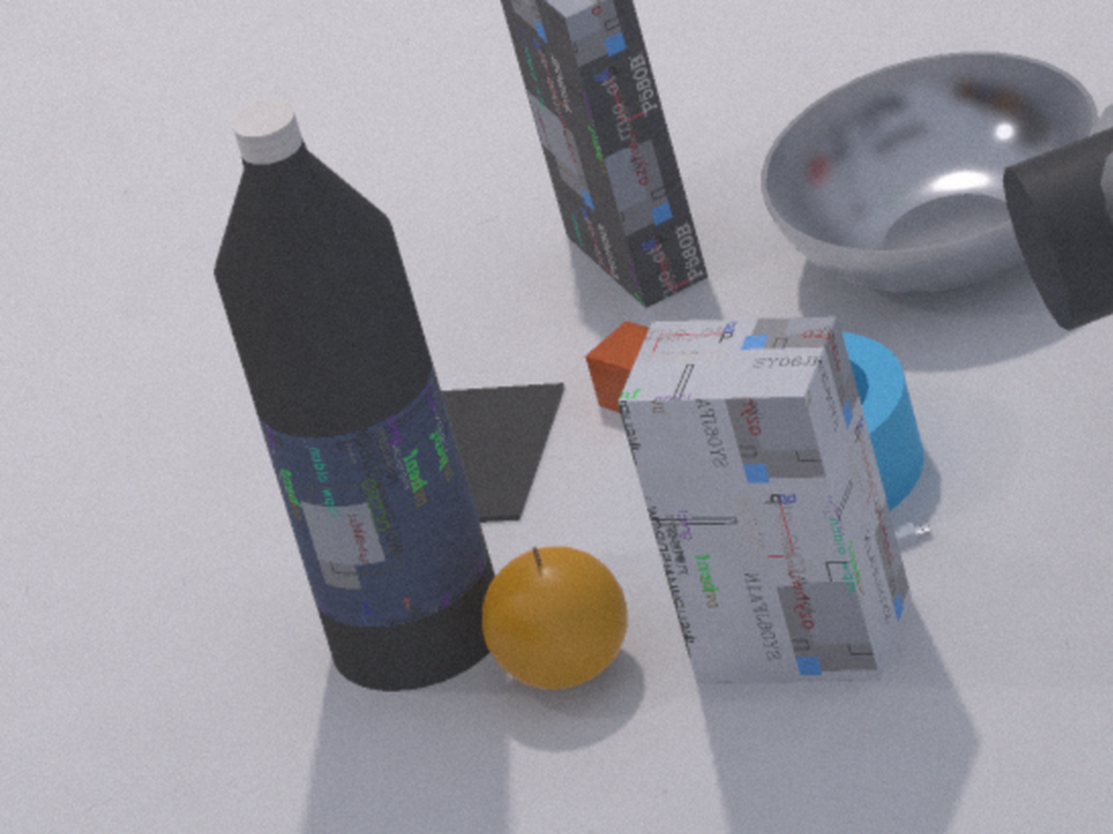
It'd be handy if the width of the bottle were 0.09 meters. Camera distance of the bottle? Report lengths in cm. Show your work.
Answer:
Physical size ≈ 8.6 cm
Edges: (258, 420), (431, 367)
Apparent size = √((431 − 258)² + (420 − 367)²) = 181 px
Focal length ≈ 9070 px
Distance = focal length × physical size ÷ apparent size = 9070 × 8.6 ÷ 181 = 431.0 cm
